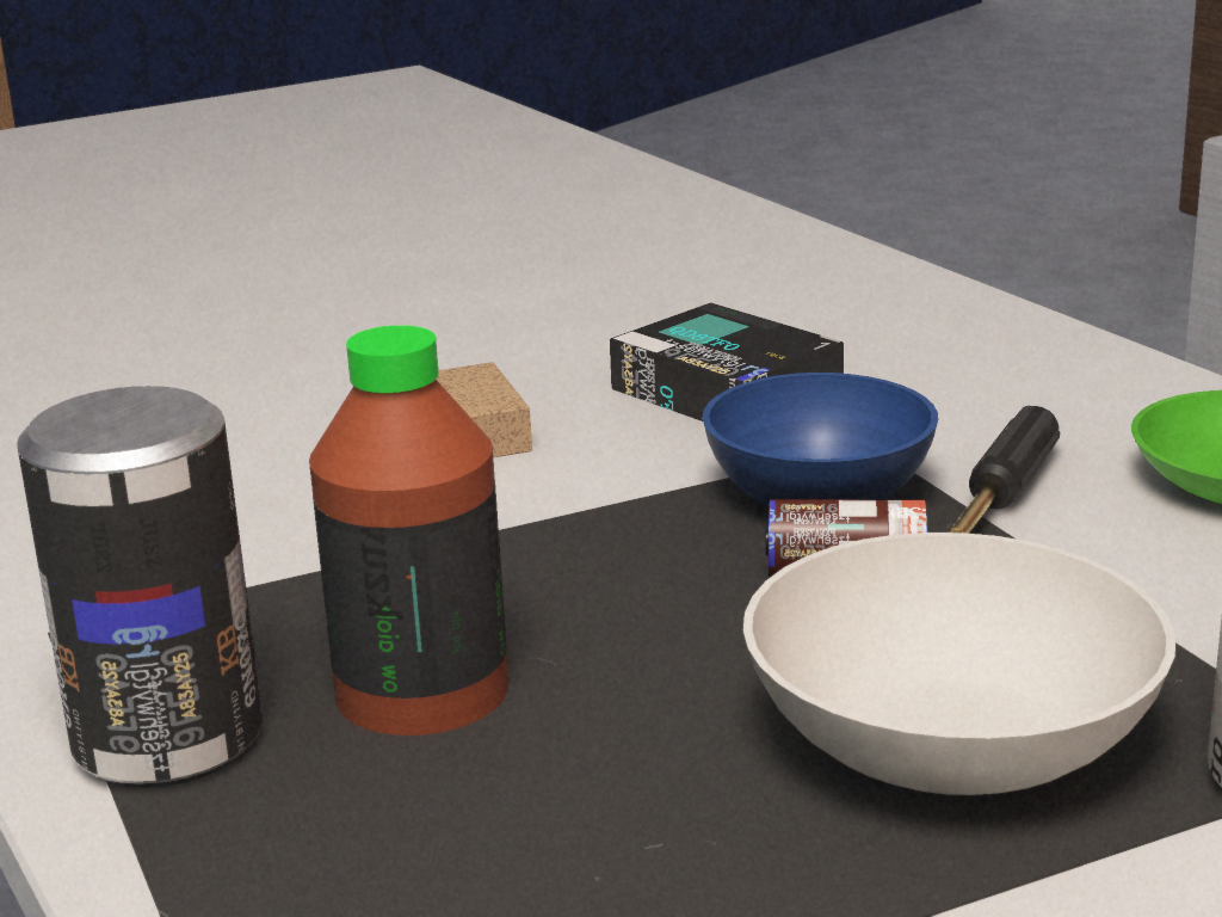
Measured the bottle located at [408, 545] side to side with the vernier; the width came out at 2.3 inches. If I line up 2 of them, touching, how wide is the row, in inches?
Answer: That would be 4.6 inches.
